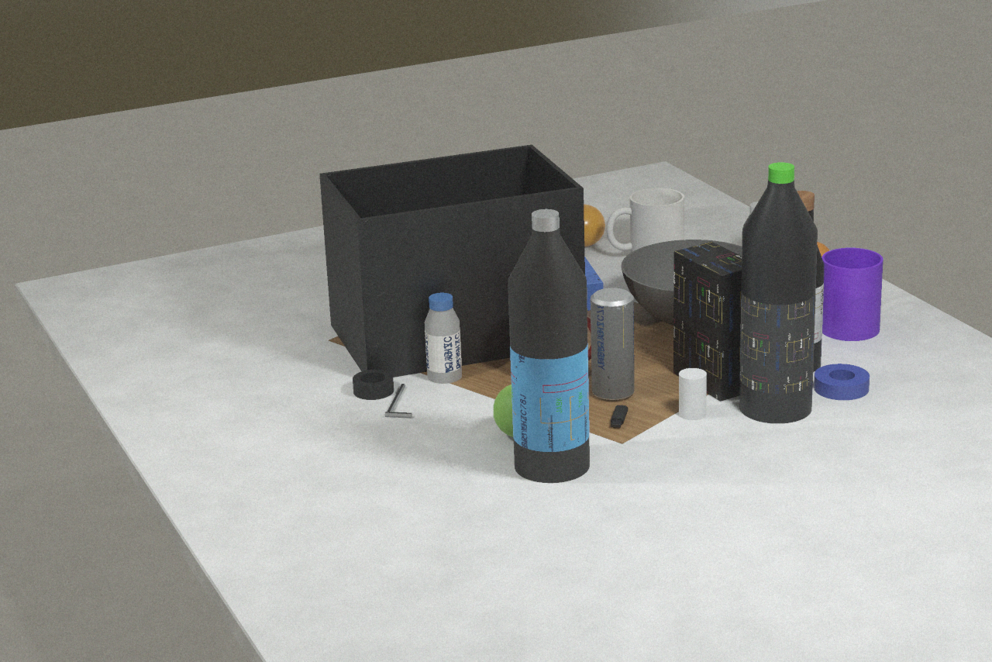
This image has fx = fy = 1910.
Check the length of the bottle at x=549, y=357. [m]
0.3 metres

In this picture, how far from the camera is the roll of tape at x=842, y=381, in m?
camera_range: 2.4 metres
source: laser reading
2.4 metres

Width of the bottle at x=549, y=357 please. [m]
0.1 metres

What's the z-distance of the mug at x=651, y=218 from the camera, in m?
2.8 metres

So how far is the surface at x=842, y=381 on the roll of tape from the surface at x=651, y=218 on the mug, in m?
0.5 metres

